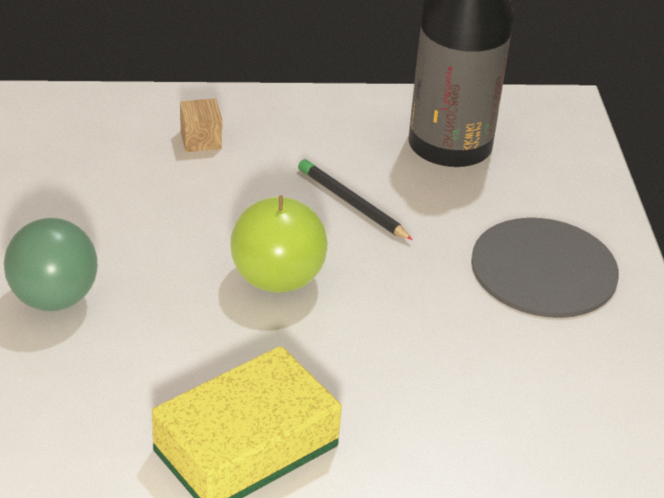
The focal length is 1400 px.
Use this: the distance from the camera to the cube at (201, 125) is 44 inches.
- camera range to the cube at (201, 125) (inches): 44
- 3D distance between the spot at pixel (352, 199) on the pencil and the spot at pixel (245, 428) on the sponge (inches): 11
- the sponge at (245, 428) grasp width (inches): 3
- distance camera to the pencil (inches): 42
